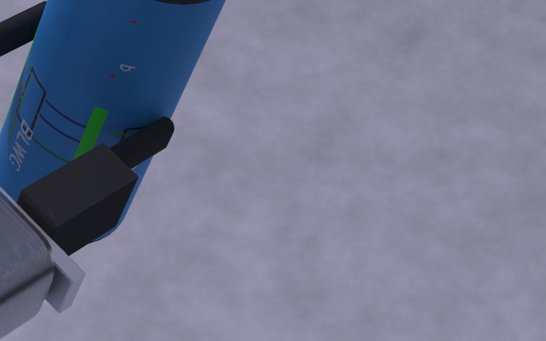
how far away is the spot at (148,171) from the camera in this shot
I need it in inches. 60.8 inches
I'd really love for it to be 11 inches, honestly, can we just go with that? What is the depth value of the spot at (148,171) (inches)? 60.8 inches
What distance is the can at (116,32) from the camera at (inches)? 20.2 inches
